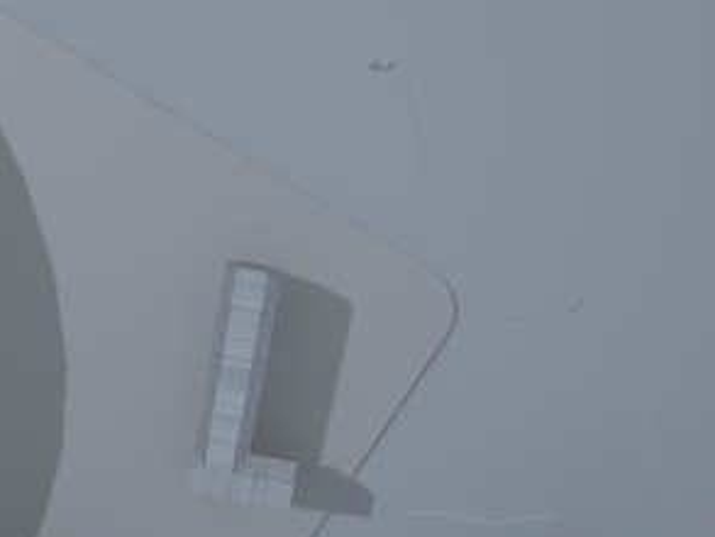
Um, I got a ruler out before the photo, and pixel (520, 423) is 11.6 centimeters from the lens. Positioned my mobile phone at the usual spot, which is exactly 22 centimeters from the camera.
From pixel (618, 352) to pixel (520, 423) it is 2.3 centimeters.
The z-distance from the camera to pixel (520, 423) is 11.6 centimeters.
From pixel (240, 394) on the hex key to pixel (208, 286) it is 2.1 centimeters.
